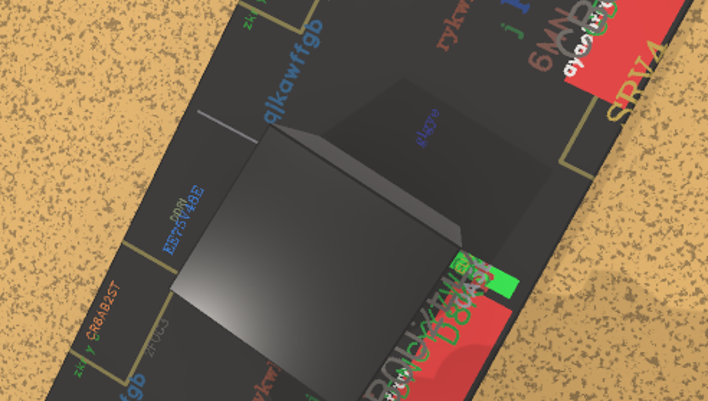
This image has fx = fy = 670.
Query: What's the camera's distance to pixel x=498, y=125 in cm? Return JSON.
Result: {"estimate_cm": 15.1}
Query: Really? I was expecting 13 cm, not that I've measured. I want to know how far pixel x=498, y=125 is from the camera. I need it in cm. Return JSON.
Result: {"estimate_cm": 15.1}
